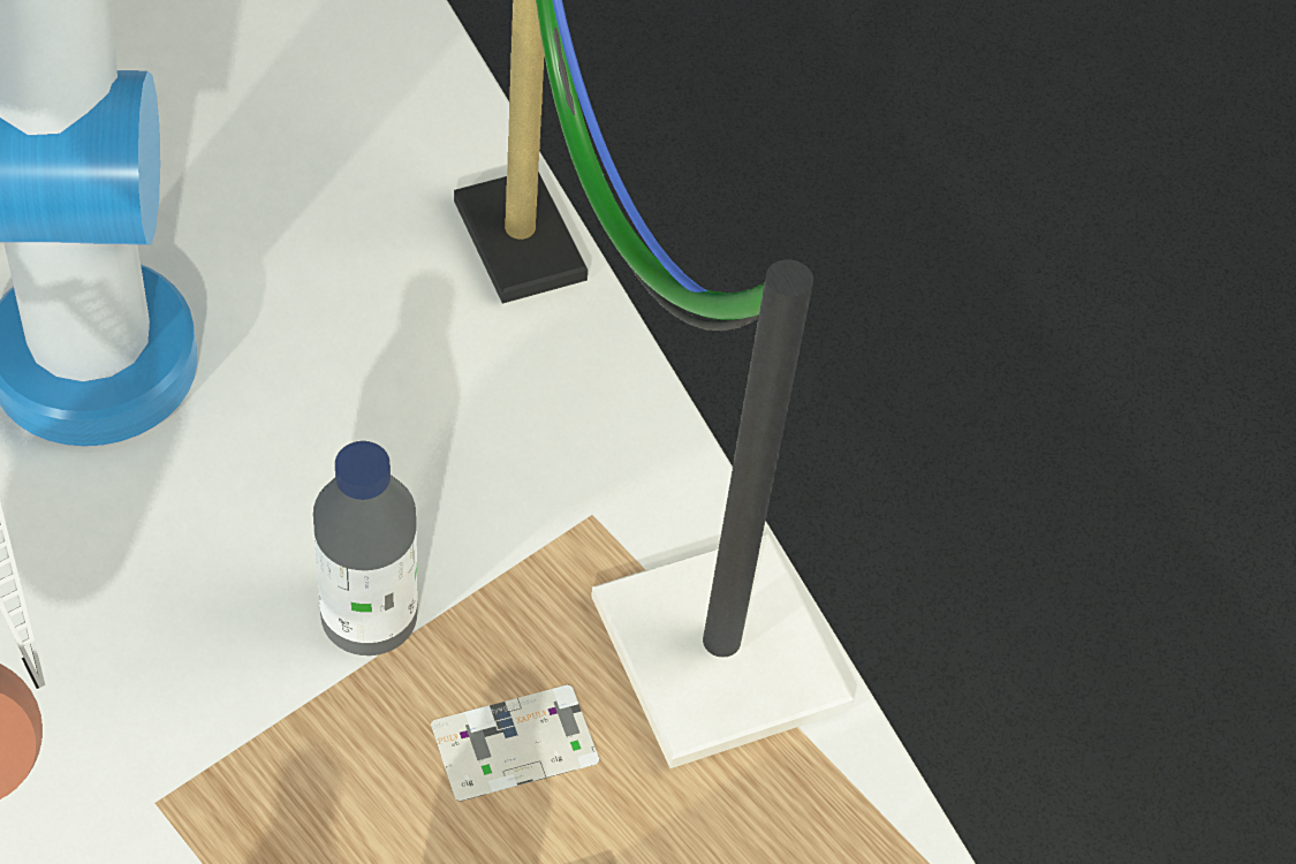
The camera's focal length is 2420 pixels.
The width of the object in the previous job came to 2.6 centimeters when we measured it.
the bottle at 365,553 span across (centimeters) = 6
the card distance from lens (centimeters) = 139
